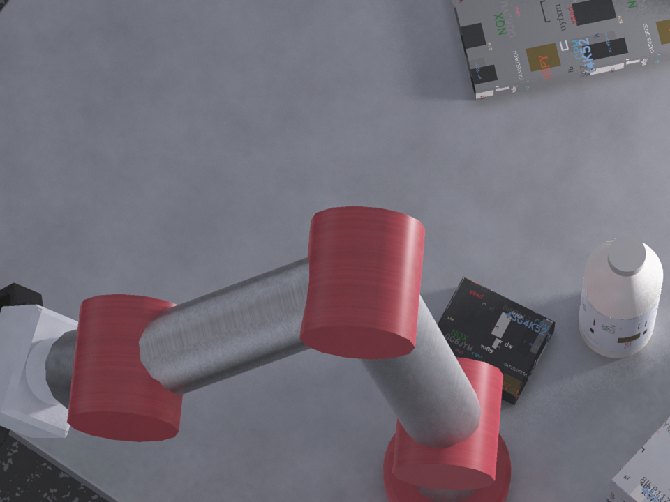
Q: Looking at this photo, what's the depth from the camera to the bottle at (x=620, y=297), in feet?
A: Around 9.8 ft.
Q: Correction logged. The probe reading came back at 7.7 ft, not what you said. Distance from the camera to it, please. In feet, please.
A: Using the given value, 7.7 ft.
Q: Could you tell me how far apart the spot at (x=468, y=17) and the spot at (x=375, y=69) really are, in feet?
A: I get 0.2 ft.
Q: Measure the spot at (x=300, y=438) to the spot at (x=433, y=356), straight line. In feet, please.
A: 1.1 ft
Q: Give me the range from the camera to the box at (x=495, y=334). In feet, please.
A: That's 8 ft.
